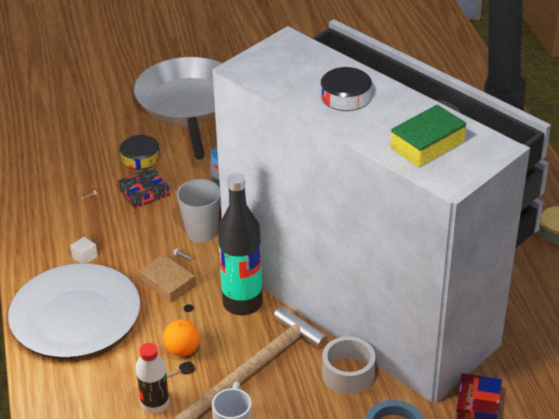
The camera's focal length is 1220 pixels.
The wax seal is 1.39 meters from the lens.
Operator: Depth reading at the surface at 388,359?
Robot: around 2.15 meters
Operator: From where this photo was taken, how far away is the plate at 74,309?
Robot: around 2.3 meters
